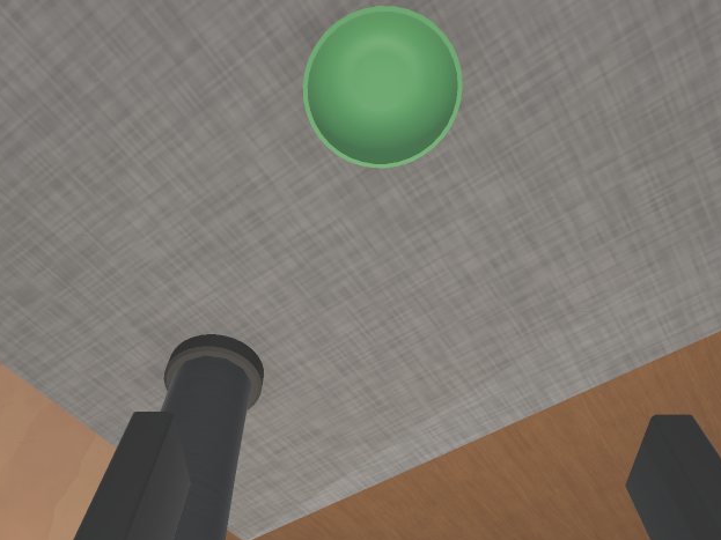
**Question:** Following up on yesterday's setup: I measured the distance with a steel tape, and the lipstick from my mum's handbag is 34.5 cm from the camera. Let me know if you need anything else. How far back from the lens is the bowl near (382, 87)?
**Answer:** About 39 cm

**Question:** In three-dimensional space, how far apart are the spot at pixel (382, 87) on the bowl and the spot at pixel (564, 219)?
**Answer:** About 18.5 cm

